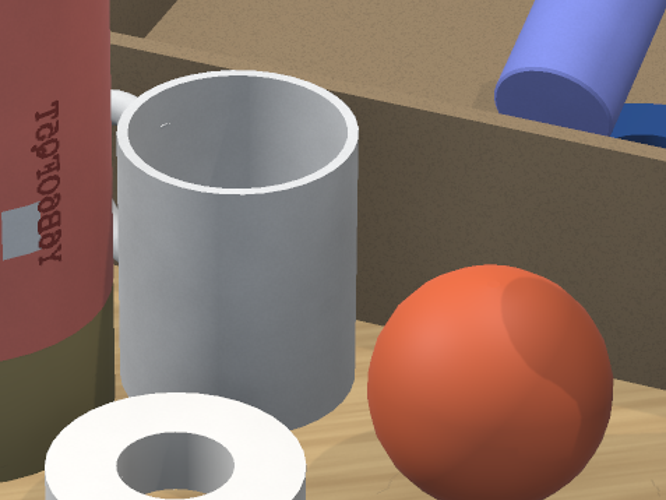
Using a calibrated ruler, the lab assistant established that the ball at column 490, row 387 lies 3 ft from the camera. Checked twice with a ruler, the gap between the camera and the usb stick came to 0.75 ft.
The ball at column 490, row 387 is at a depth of 3 ft.
